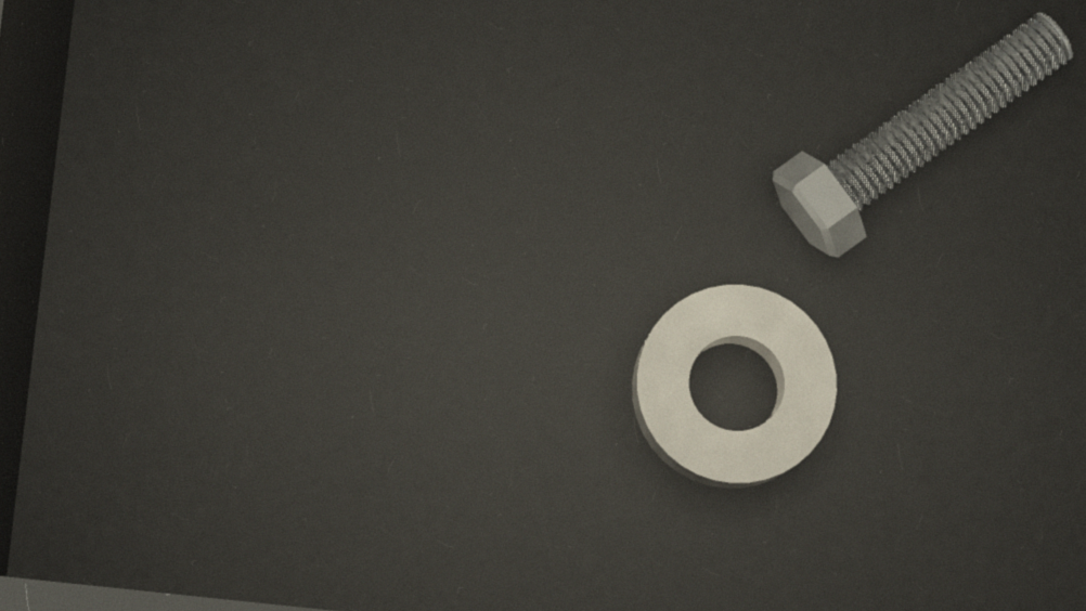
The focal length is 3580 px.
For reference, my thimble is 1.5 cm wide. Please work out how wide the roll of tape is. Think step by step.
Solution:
Depth ≈ 118.9 cm
Edges: (661, 459), (806, 315)
Apparent span = √((806 − 661)² + (459 − 315)²) = 204 px
Real span = depth × apparent span / focal length = 118.9 × 204 / 3580 = 6.8 cm
